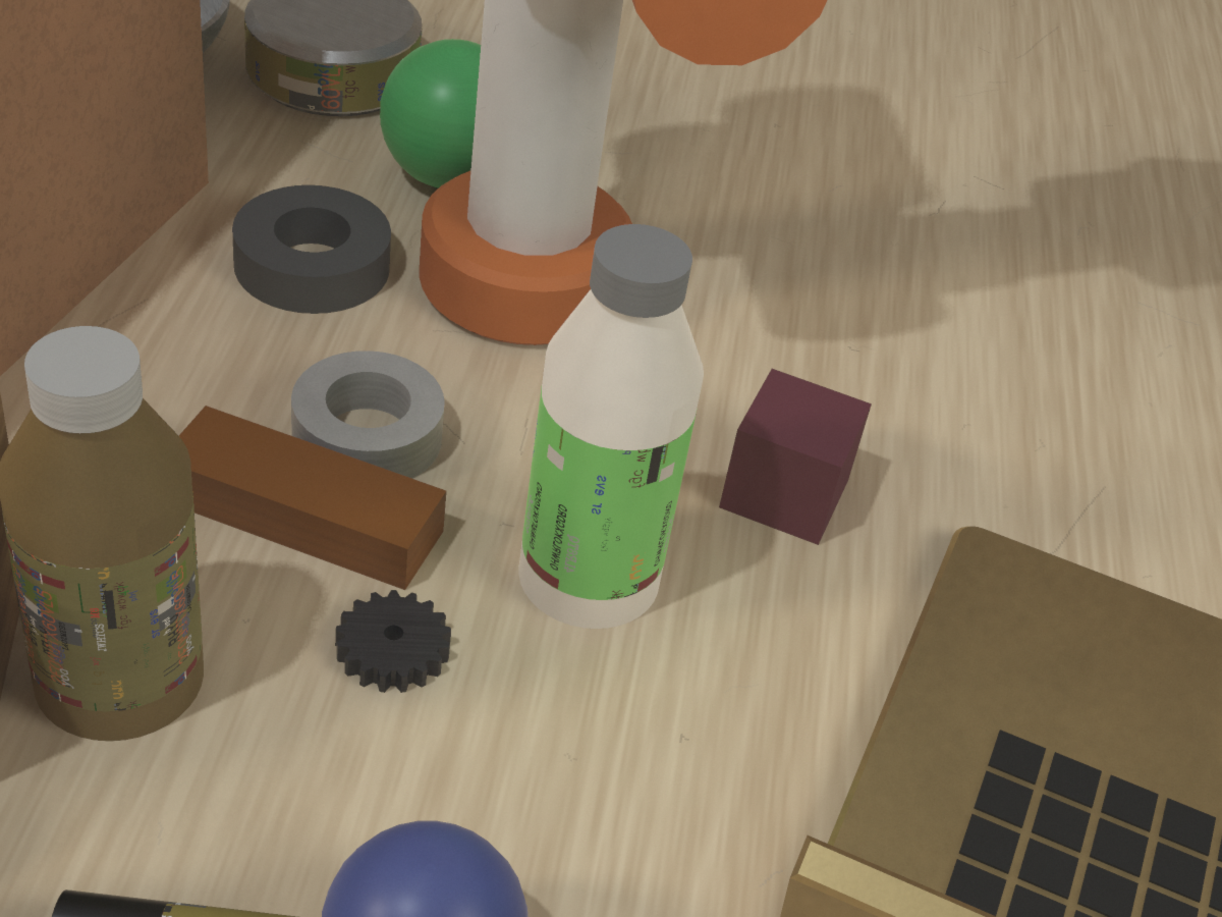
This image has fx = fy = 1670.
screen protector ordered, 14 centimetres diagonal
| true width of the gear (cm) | 3.8 |
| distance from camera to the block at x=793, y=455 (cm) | 60.5 |
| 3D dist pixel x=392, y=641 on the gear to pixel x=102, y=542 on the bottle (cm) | 12.2 |
